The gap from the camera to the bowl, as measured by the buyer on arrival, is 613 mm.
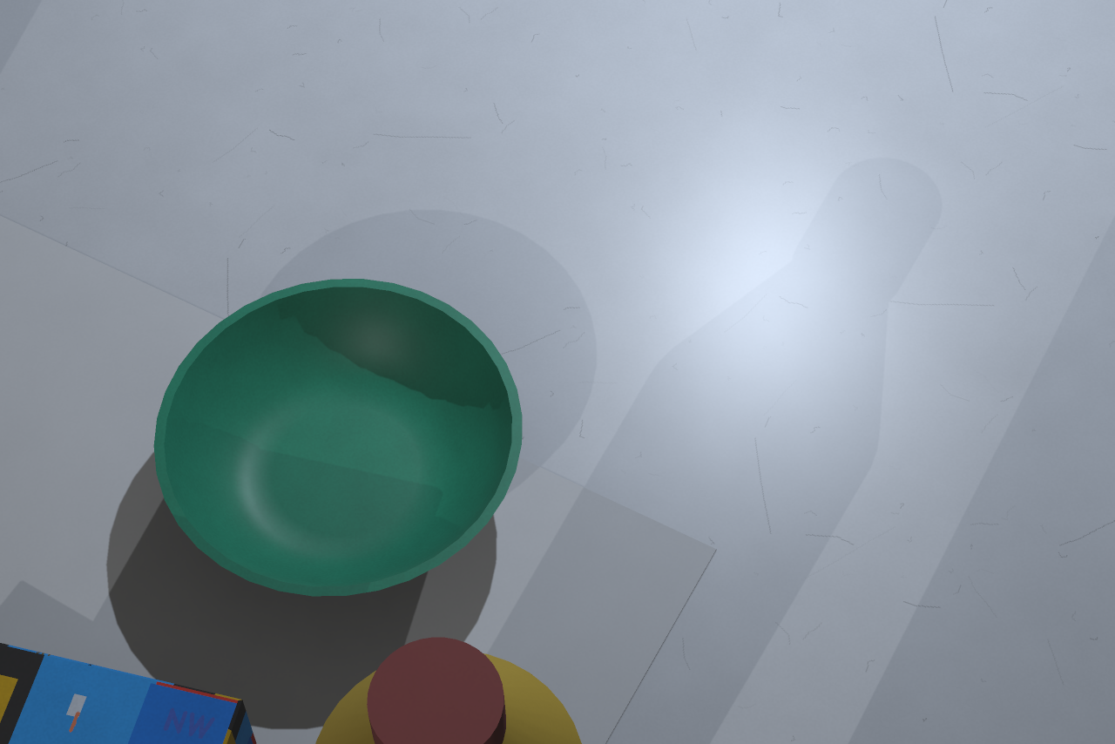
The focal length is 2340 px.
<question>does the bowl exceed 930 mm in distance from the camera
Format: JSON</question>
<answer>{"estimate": false}</answer>
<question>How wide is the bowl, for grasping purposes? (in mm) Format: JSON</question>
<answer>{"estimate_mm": 92}</answer>
